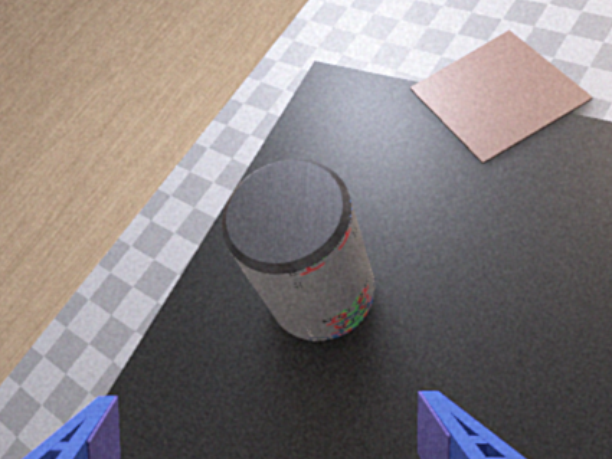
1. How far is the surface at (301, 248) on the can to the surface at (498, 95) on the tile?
24.2 cm.
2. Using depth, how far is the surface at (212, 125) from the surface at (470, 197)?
22.8 cm.
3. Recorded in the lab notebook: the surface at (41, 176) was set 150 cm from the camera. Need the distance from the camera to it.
150 cm.
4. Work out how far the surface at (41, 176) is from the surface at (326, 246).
135.4 cm.
